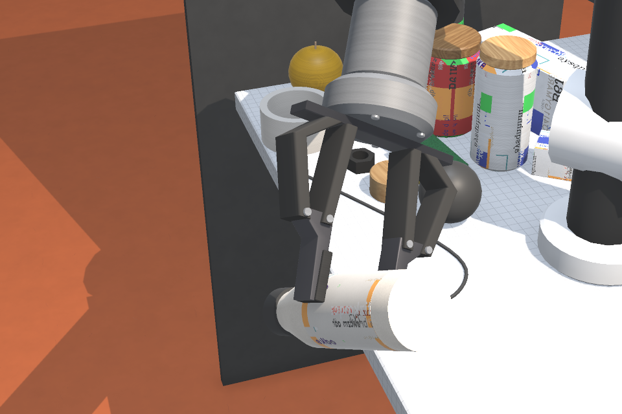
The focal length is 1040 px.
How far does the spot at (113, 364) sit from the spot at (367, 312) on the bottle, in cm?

174.5

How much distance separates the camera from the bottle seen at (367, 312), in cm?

53.8

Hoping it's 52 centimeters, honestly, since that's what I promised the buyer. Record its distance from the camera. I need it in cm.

53.8

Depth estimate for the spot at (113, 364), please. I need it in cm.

220.1

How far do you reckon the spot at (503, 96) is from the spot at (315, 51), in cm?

30.4

